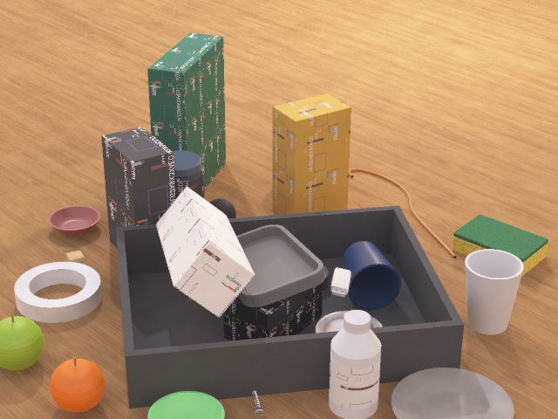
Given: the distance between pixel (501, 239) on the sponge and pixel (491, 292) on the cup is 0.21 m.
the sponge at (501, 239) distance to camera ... 1.59 m
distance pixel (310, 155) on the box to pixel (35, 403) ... 0.56 m
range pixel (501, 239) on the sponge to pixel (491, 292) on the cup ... 0.21 m
